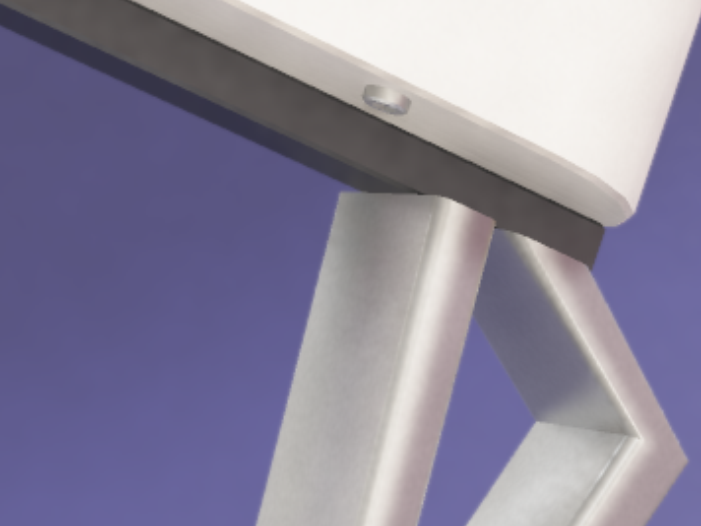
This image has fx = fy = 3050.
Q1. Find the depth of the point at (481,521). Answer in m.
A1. 0.346

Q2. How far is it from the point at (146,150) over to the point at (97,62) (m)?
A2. 1.227

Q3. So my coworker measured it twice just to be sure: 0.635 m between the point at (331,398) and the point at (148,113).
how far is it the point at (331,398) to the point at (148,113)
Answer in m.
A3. 0.635

